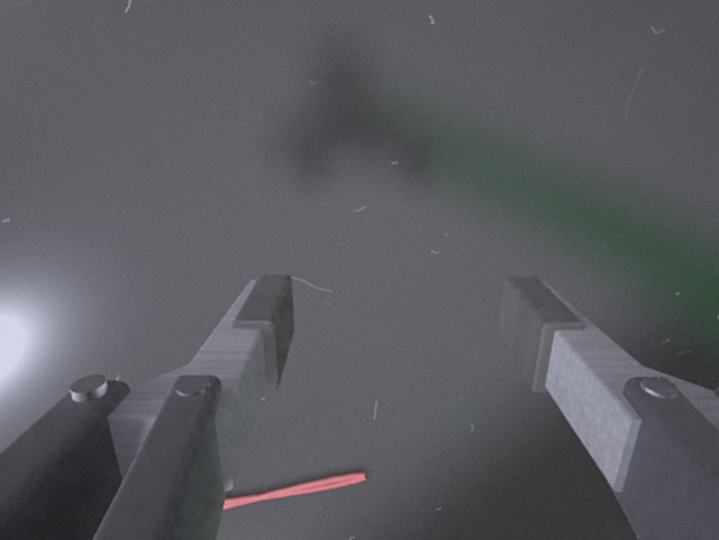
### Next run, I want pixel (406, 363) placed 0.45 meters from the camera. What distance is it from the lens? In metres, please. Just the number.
0.219

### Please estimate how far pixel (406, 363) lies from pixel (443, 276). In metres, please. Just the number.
0.049

